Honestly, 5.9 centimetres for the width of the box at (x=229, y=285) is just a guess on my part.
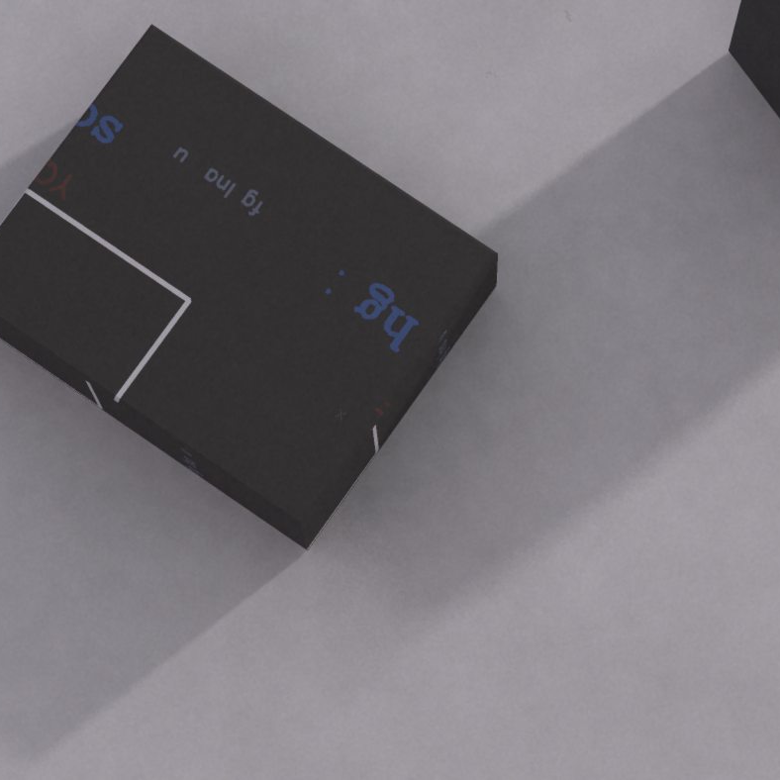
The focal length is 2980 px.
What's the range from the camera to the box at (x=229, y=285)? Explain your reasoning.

True size ≈ 9.0 cm
Edge pixels: (49, 159), (409, 406)
Size in the image = √((409 - 49)² + (406 - 159)²) = 437 px
Distance = focal length × true size / size in the image = 2980 × 9.0 / 437 = 61.4 cm
